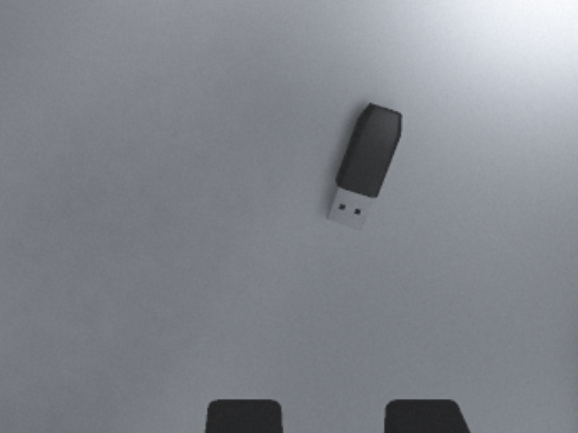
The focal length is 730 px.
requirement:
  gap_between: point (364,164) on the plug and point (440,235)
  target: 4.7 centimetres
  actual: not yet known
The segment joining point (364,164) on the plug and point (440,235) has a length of 4 centimetres.
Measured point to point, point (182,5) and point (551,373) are 18.1 centimetres apart.
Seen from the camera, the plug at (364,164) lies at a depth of 23.1 centimetres.
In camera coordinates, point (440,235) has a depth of 24.9 centimetres.
